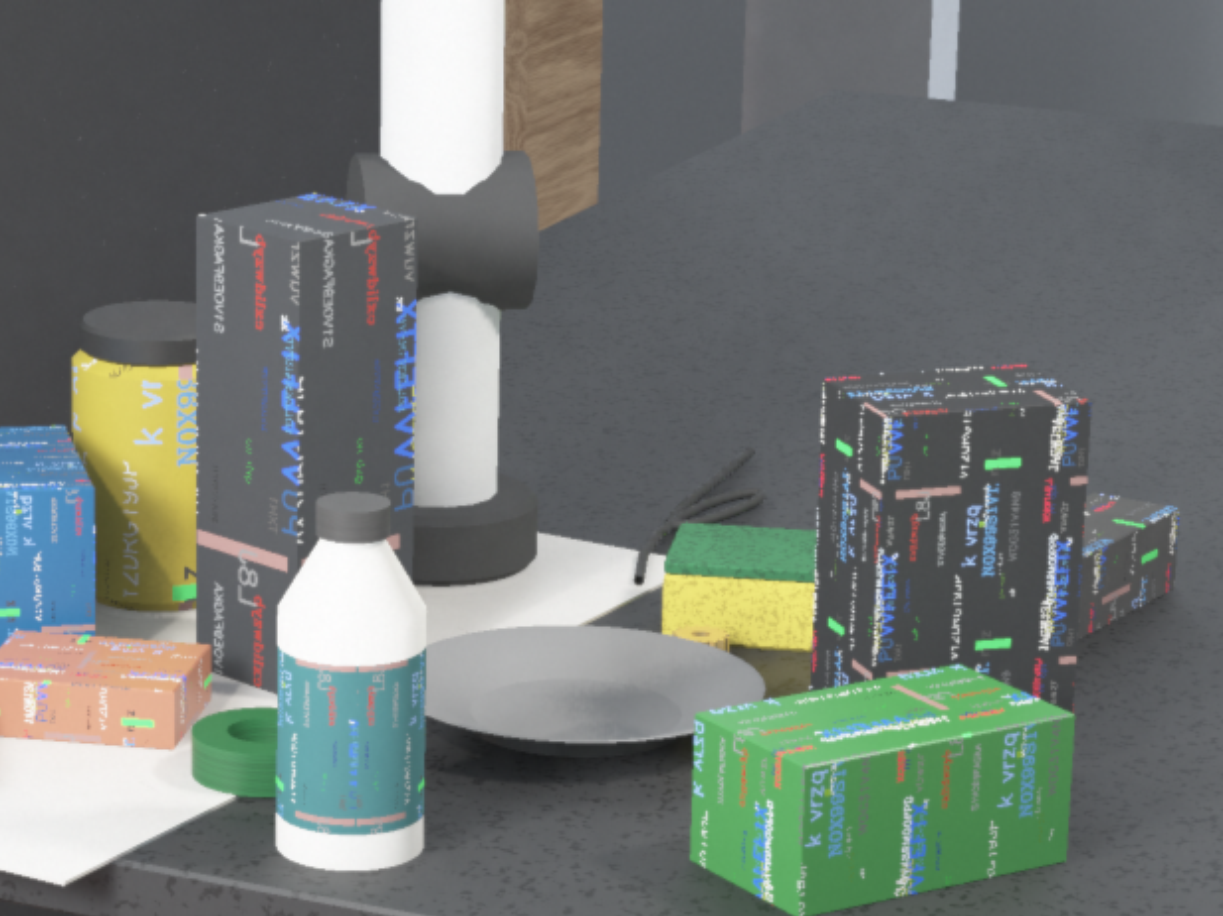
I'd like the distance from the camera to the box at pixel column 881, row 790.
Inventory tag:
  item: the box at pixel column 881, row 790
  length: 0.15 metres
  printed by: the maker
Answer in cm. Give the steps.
Physical span ≈ 15.0 cm (as stated)
Edge pixels: (692, 826), (1070, 755)
Span in the image = √((1070 − 692)² + (826 − 755)²) = 385 px
Focal length ≈ 4600 px
Depth = focal length × physical span / span in the image = 4600 × 15.0 / 385 = 179.2 cm
